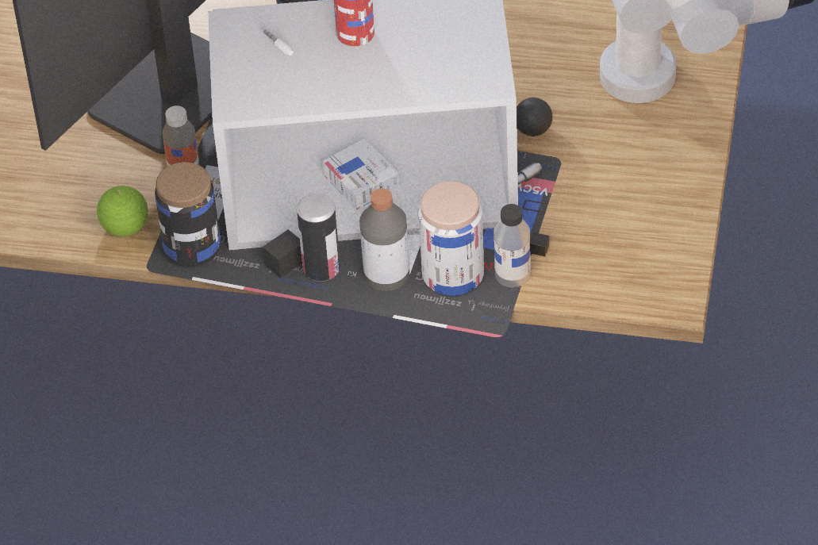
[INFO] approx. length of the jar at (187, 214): 0.15 meters
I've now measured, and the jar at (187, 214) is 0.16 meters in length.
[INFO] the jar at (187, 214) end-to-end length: 0.16 meters
